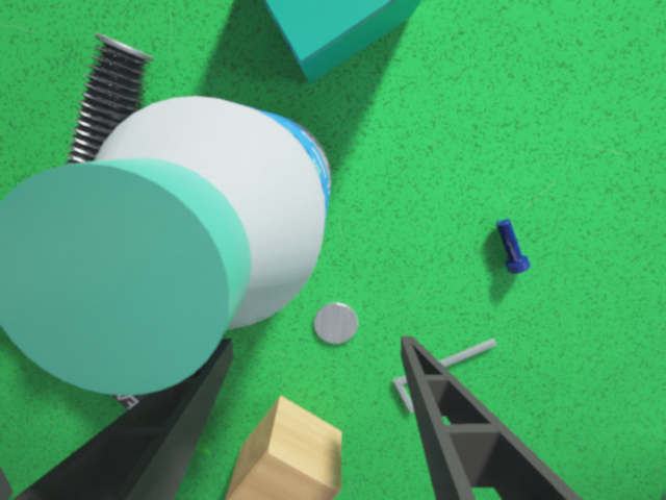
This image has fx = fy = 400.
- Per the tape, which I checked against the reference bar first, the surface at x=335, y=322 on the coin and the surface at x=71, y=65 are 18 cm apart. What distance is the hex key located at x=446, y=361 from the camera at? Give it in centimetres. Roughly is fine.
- Depth: 23 cm.
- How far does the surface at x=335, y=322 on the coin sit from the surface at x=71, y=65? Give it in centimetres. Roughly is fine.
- 18 cm
